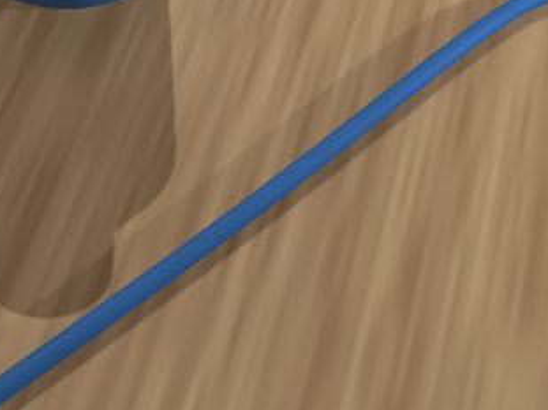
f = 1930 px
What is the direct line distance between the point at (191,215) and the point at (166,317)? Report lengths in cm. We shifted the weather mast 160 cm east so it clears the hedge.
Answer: Approximately 3.7 cm
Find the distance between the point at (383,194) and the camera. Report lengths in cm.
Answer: Approximately 52.2 cm
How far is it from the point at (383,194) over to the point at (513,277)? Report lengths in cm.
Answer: Approximately 4.3 cm
